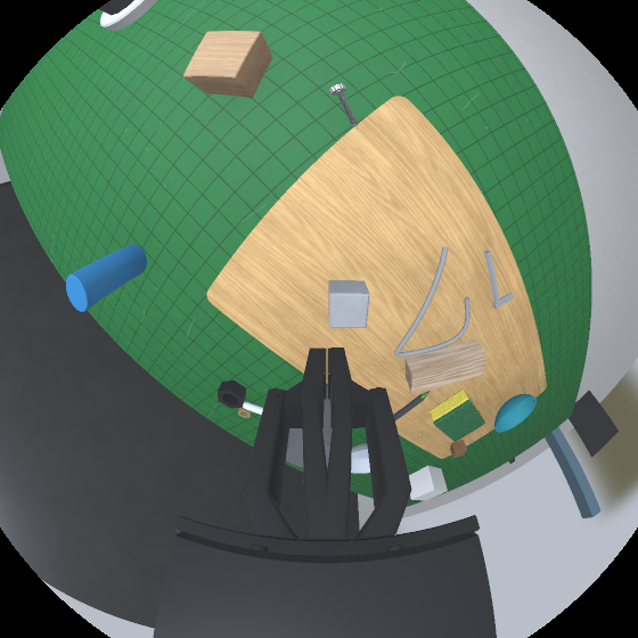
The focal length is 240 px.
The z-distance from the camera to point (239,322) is 22.5 centimeters.
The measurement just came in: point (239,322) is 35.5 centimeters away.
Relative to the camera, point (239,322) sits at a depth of 35.5 centimeters.
